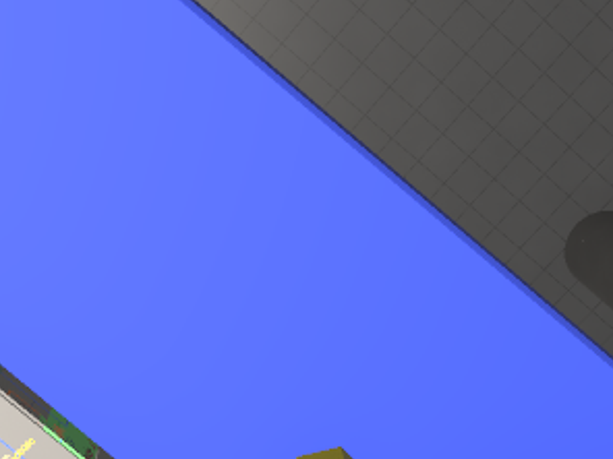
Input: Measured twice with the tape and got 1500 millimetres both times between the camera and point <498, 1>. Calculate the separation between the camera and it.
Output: 1500 millimetres
